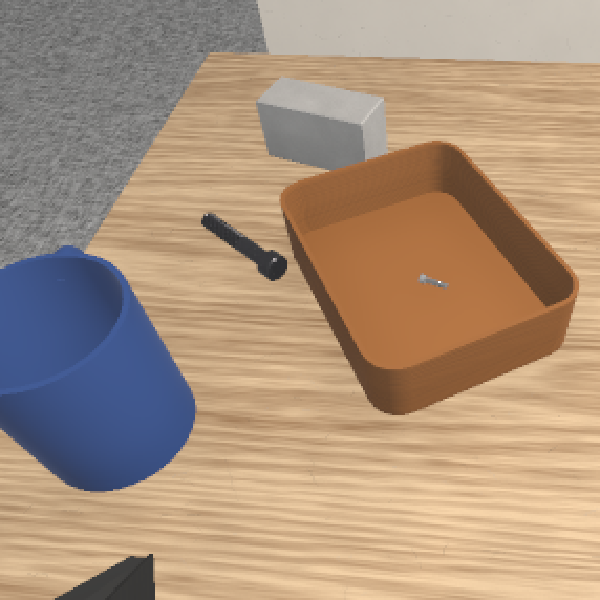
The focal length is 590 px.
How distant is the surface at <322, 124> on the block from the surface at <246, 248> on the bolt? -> 11.8 cm.
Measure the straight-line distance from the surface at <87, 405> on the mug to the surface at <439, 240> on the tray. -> 25.3 cm.
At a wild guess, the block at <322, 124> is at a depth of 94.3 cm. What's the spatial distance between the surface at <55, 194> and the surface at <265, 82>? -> 178.6 cm.
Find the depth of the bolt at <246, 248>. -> 42.6 cm.
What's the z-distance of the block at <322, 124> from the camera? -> 46.8 cm.
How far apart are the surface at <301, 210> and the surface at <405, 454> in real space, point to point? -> 19.6 cm.
